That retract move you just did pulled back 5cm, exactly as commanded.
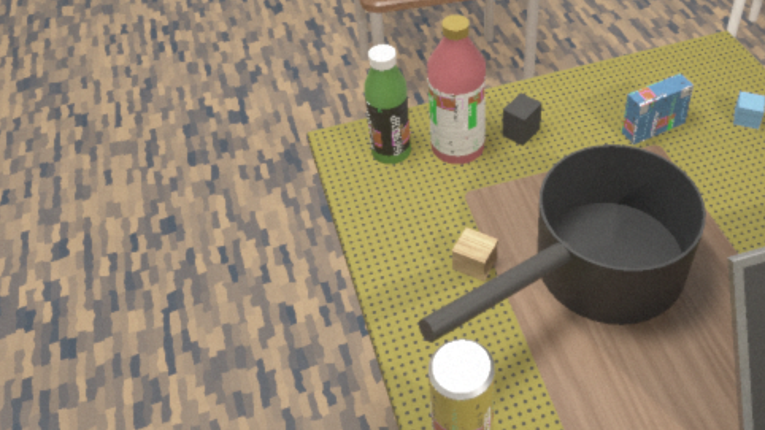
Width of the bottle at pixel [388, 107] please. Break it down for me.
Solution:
Distance ≈ 92.4 cm
Opposite edges: (367, 106), (407, 102)
Size in the image = sqrt((407 - 367)^2 + (106 - 102)^2) = 40 px
Focal length ≈ 800 px
Real size = distance * size in the image / focal length = 92.4 * 40 / 800 = 4.6 cm
